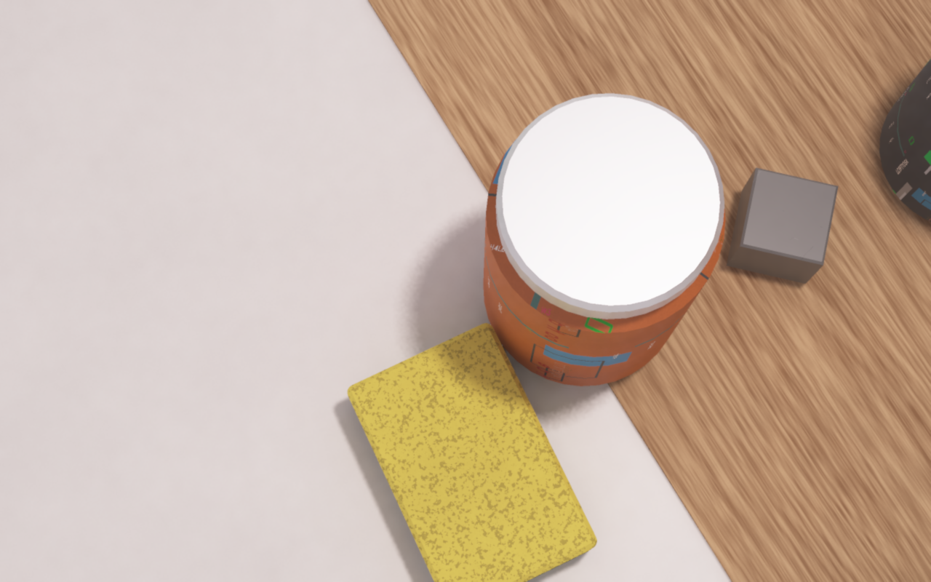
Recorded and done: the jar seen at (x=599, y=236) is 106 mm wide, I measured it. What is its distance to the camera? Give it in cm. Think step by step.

Physical size ≈ 10.6 cm (from the question)
Edges: (495, 171), (692, 302)
Apparent size = sqrt((692 - 495)^2 + (302 - 171)^2) = 237 px
Focal length ≈ 1470 px
Depth = focal length * physical size / apparent size = 1470 * 10.6 / 237 = 65.7 cm
